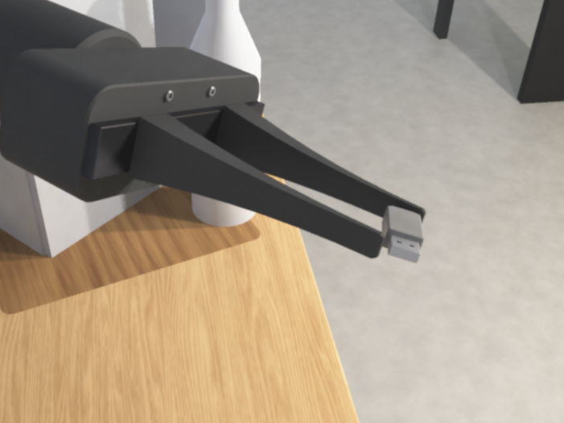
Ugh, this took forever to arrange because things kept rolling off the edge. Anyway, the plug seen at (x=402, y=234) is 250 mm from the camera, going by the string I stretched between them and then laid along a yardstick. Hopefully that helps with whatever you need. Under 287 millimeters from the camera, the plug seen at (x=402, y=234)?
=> yes
